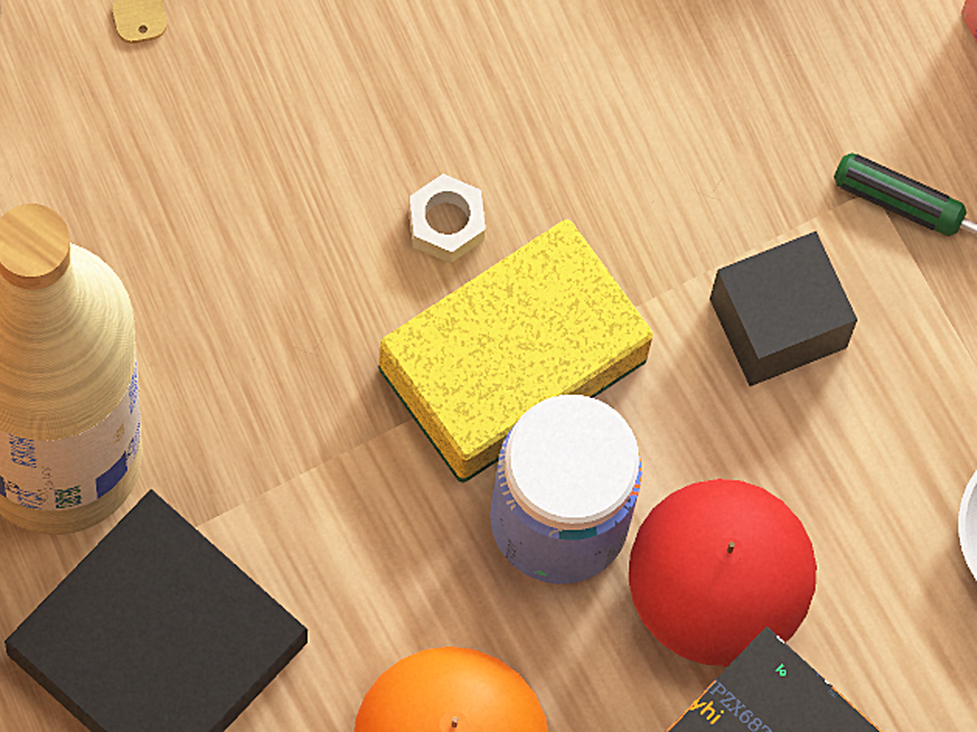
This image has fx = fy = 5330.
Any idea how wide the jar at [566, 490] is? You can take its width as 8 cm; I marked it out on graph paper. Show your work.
True size ≈ 8.0 cm (as stated)
So the width is 8.0 cm.
